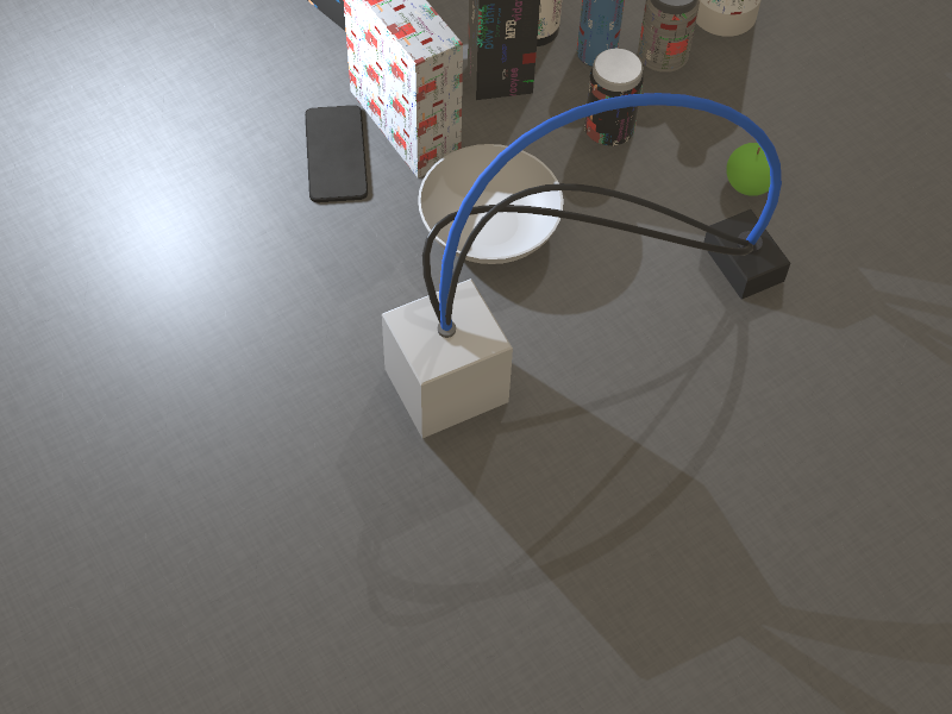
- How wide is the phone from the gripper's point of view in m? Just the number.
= 0.07
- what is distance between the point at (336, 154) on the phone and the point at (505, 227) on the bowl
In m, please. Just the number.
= 0.24
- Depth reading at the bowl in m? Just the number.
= 1.78
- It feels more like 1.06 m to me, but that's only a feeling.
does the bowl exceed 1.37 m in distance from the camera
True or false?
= true
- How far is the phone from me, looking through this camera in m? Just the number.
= 1.83
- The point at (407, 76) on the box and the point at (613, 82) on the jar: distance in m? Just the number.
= 0.25
